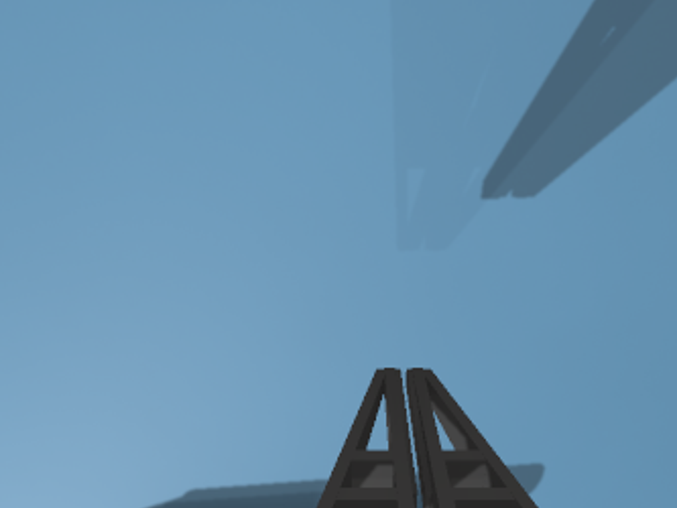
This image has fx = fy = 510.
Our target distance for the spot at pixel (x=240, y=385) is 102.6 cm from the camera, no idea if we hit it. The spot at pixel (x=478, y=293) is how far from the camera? approximately 12.3 cm
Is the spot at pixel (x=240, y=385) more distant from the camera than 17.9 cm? no
